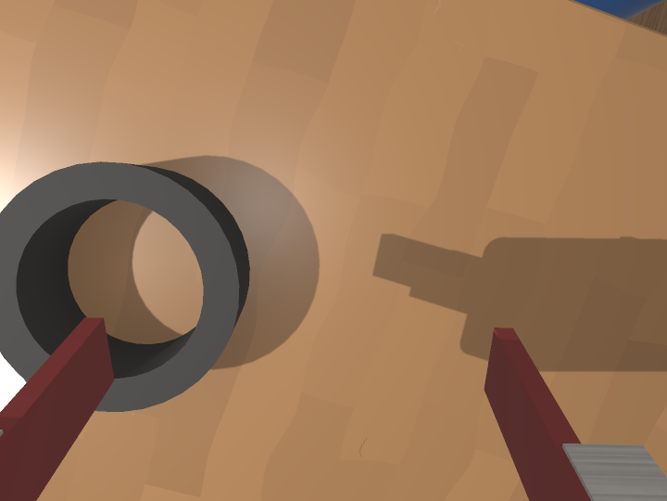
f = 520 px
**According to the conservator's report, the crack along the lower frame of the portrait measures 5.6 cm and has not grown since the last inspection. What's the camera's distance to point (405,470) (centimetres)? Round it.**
29 cm.

